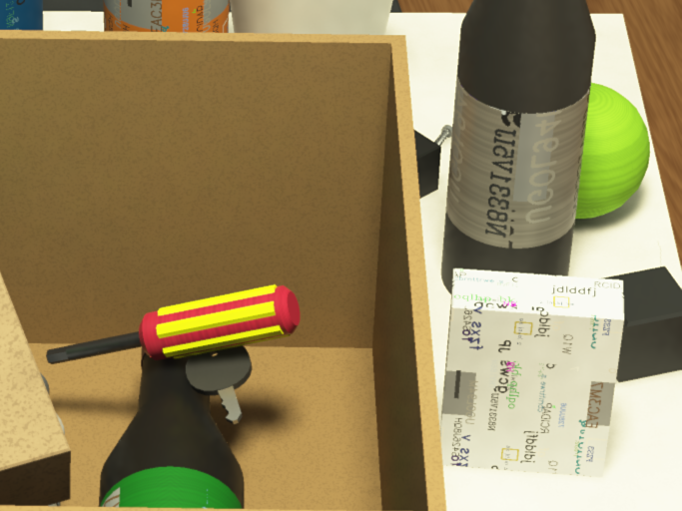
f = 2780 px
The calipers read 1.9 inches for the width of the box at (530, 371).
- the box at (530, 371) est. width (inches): 1.9
